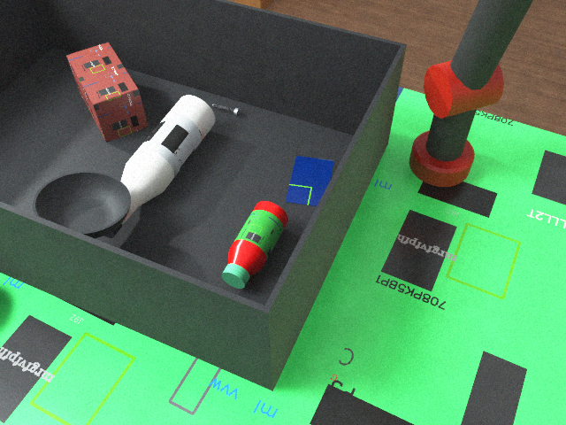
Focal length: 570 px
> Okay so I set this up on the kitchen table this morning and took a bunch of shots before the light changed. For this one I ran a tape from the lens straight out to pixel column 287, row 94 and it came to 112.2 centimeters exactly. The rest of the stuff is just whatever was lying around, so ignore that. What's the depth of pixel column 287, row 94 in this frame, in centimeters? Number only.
112.2
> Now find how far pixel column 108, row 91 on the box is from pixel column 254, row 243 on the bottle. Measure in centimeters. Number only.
42.9
